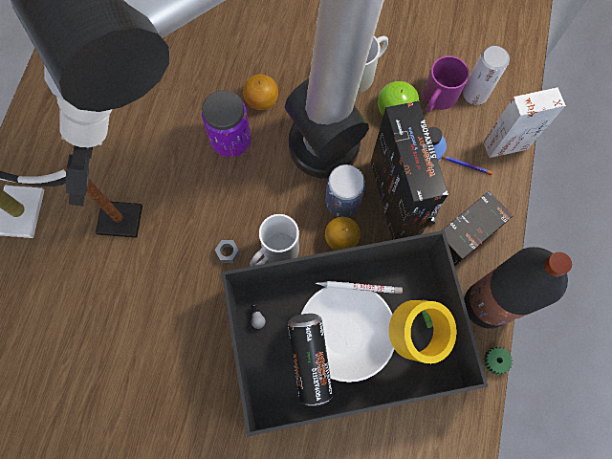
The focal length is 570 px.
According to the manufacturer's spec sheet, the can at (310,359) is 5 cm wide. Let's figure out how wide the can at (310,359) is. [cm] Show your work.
Real size ≈ 5.0 cm (given)
No estimate is needed, so the answer is 5.0 cm.
